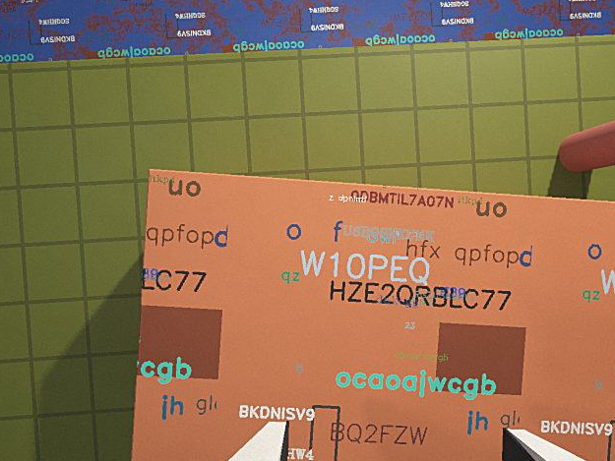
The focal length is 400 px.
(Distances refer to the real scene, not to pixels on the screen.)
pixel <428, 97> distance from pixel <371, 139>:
5.4 centimeters
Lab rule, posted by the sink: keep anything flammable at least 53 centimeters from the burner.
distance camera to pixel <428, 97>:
30.6 centimeters
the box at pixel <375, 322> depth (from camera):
21.1 centimeters
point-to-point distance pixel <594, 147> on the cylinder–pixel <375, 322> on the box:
20 centimeters
